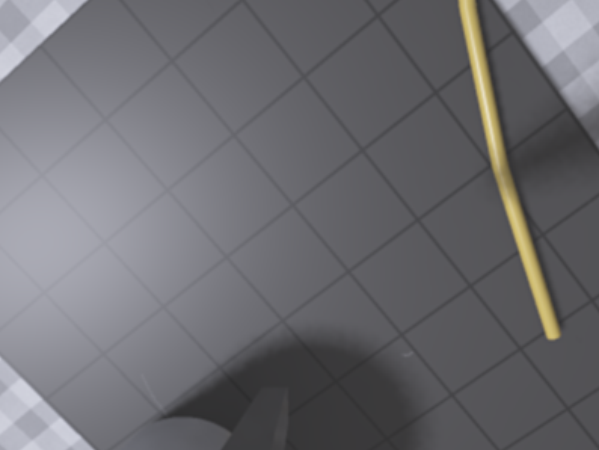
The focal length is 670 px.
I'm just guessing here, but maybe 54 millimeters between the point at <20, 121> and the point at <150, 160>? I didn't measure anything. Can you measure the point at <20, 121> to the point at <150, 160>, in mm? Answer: About 48 millimeters
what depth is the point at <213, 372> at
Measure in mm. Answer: About 272 millimeters
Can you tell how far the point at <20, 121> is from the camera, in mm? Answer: About 254 millimeters
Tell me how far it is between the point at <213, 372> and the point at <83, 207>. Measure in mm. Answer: About 81 millimeters
